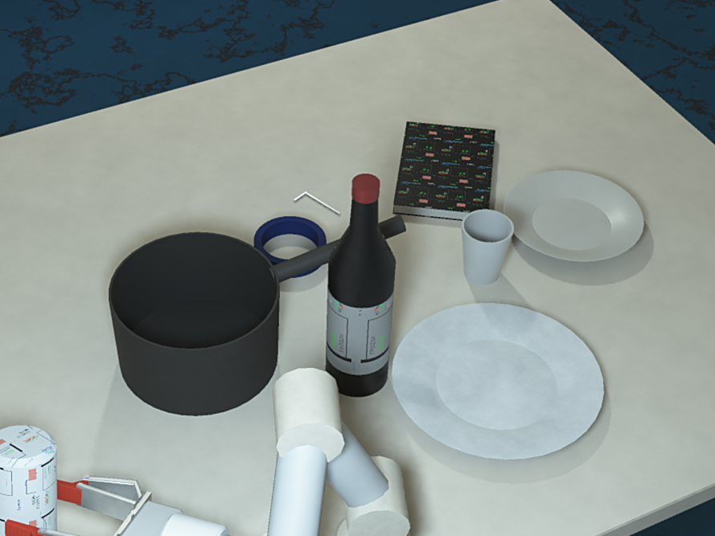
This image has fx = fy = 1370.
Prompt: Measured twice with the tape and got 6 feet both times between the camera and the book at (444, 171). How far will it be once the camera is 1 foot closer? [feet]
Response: 5

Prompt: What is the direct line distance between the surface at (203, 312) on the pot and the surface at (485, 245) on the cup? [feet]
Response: 1

